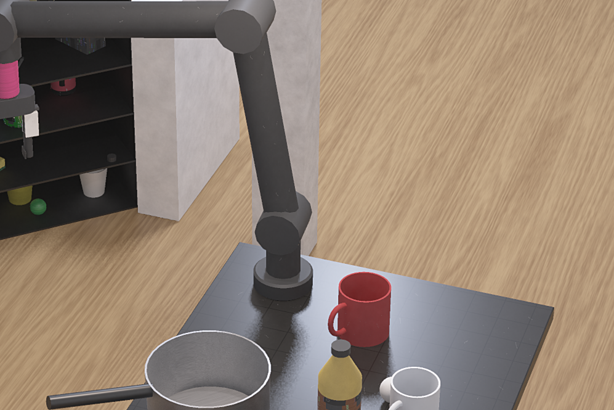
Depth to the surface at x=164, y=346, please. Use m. Approx. 3.12 meters.
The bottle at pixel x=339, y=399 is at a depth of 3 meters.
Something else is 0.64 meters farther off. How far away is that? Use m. 3.64 meters.
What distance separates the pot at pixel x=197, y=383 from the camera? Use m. Approx. 3.2 meters.
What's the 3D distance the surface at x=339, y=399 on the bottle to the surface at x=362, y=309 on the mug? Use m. Approx. 0.3 meters.
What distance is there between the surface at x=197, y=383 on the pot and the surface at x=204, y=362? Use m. Approx. 0.04 meters.
